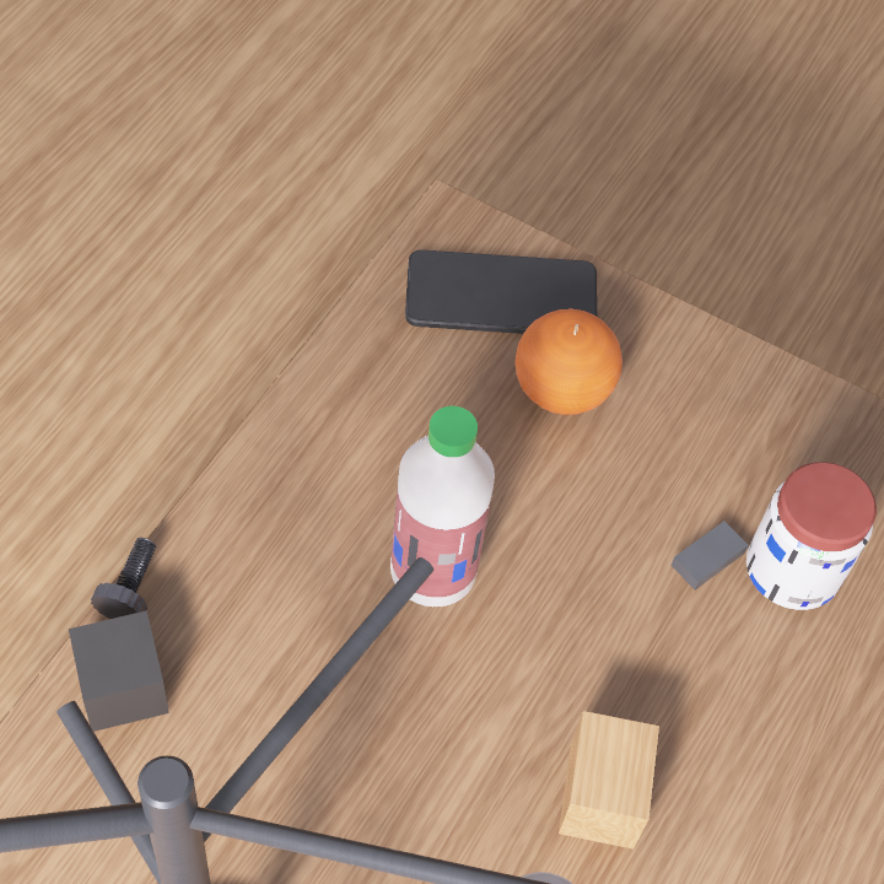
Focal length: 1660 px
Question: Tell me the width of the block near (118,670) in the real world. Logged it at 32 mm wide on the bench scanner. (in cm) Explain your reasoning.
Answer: Physical size = 3.2 cm (from the question)
Answer: 3.2 cm
